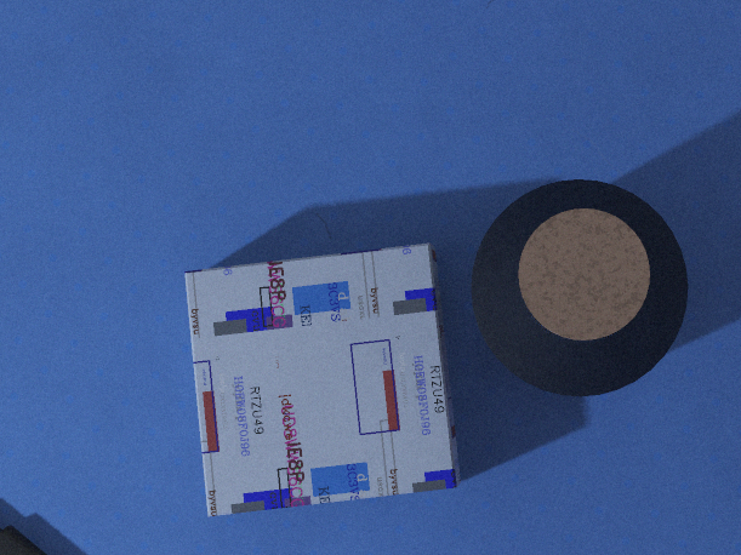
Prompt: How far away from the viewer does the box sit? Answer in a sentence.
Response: The depth is 25.1 in.

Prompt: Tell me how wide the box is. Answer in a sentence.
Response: My estimate is 3.3 in.

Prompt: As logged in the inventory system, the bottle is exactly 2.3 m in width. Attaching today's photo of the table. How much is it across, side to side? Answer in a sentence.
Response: I think there's been a mix-up: it looks like 2.3 in, not 2.3 m.

